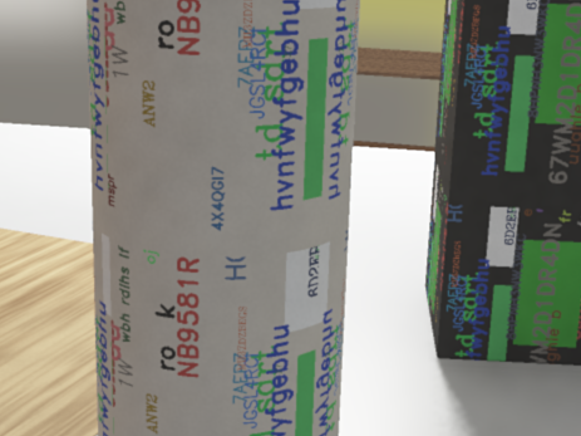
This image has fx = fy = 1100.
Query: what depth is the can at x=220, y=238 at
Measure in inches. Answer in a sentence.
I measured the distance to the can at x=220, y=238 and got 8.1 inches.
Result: You said it's 8.1 inches.
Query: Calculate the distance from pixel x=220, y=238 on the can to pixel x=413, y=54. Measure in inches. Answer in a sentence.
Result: It comes to 78.5 inches.
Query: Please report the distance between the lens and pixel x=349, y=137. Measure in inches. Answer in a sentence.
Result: The camera is 8.6 inches from pixel x=349, y=137.
